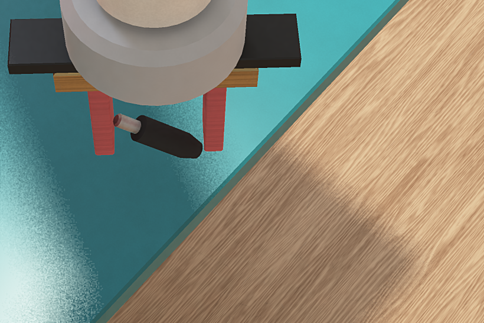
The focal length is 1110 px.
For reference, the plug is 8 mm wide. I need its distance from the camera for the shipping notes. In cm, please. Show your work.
True size = 0.8 cm (from the question)
Edges: (153, 147), (162, 122)
Size in pixels = sqrt((162 - 153)^2 + (147 - 122)^2) = 27 px
Depth = focal length * true size / size in pixels = 1110 * 0.8 / 27 = 32.9 cm
